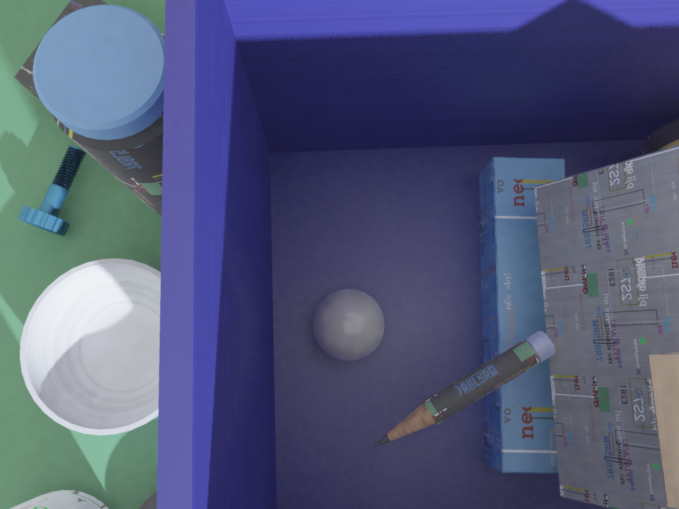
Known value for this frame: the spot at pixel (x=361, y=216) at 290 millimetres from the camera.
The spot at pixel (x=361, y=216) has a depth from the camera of 290 millimetres.
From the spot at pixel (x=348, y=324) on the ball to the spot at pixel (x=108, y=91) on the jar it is 128 millimetres.
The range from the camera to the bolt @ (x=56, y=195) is 278 millimetres.
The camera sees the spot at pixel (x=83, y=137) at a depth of 193 millimetres.
